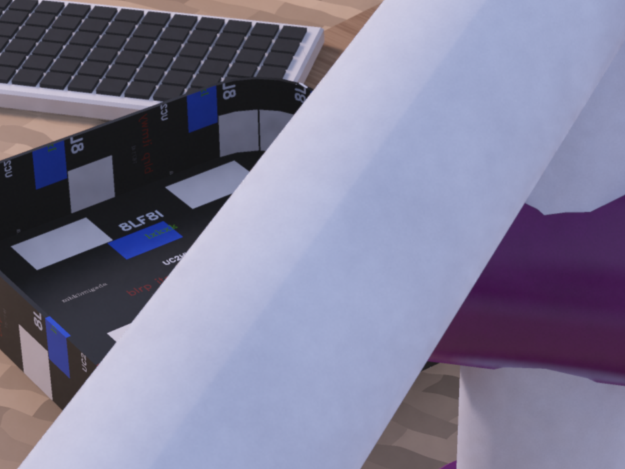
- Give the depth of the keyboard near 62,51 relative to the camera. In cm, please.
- About 136.4 cm.
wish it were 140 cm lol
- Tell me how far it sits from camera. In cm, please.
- About 136.4 cm.
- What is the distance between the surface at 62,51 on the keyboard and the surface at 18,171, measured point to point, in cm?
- About 19.5 cm.
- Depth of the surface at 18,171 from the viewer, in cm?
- About 118.8 cm.
